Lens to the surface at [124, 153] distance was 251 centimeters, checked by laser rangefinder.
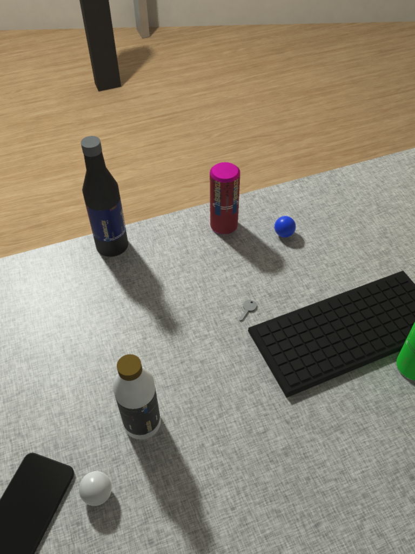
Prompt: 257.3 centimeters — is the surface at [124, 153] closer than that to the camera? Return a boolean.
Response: True

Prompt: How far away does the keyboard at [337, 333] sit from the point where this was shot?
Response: 80.4 centimeters

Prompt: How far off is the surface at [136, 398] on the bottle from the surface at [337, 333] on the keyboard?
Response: 32.8 centimeters

